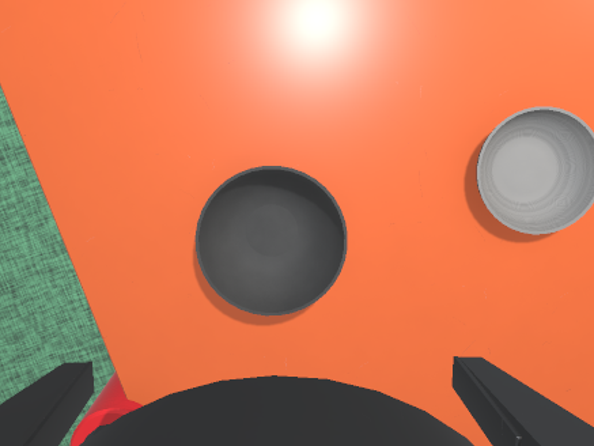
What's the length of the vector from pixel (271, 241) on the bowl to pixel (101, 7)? About 281 mm.
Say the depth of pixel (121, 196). That's 428 mm.
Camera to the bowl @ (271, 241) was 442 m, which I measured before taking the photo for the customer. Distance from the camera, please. That 442 m doesn't fit this picture. I'd estimate 442 mm.
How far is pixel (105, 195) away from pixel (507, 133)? approx 403 mm
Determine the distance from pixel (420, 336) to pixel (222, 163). ~272 mm
